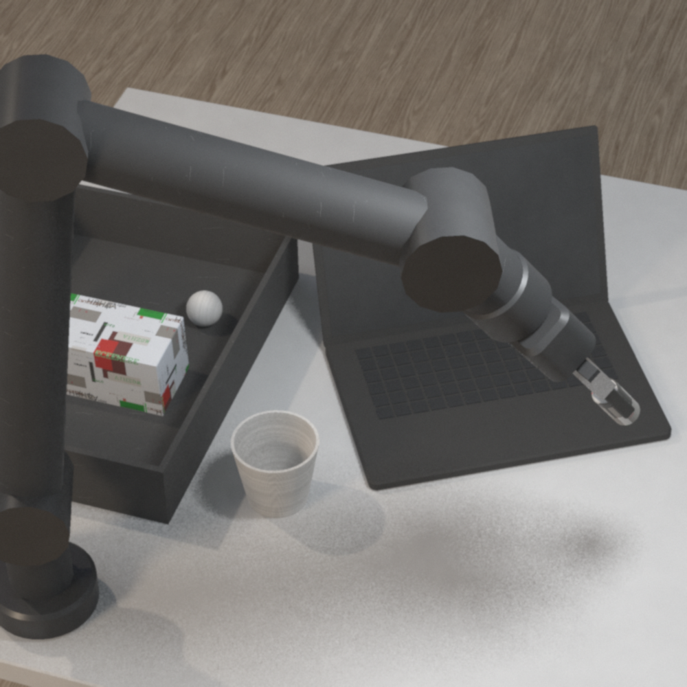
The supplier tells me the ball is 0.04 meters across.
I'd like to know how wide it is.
0.04 meters
